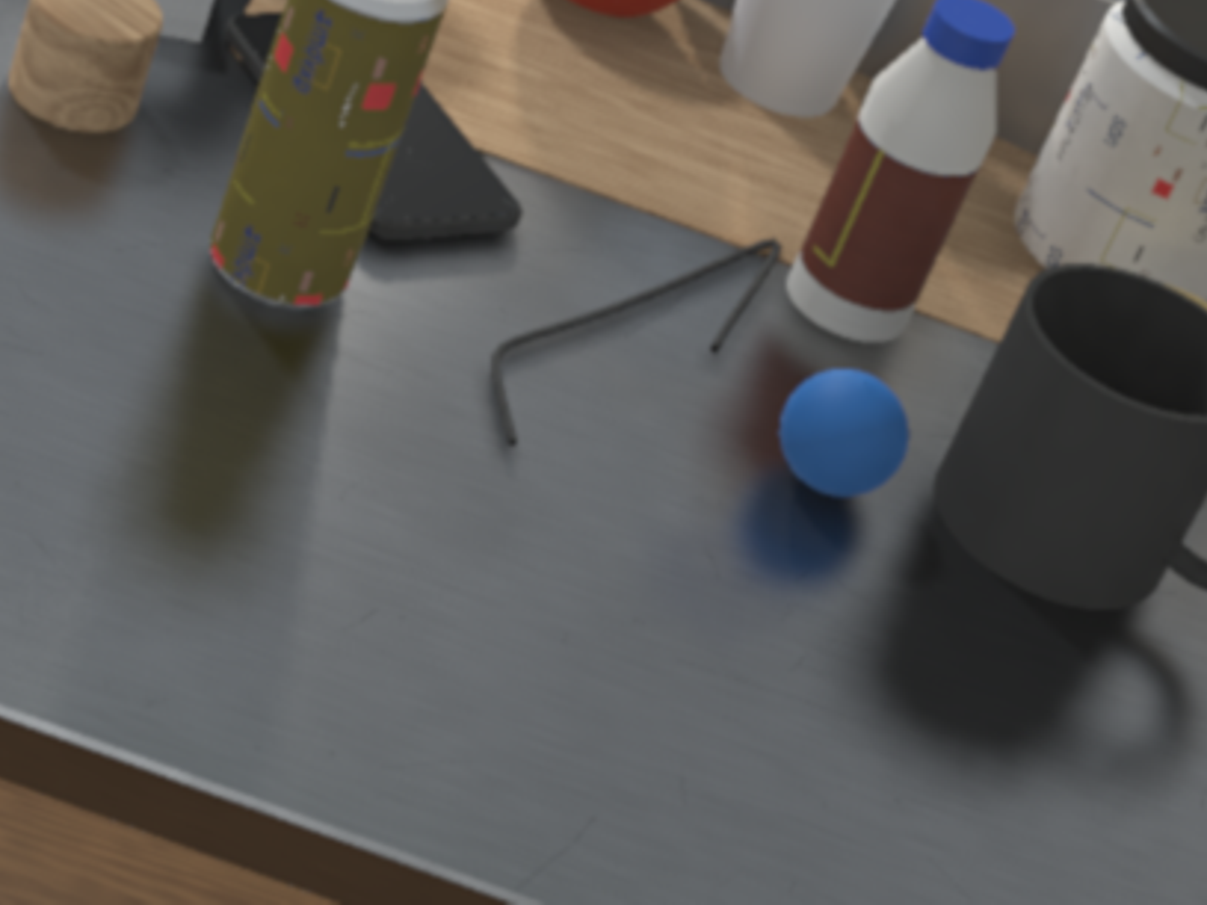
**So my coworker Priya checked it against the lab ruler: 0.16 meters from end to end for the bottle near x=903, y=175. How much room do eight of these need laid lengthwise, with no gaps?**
1.28 meters

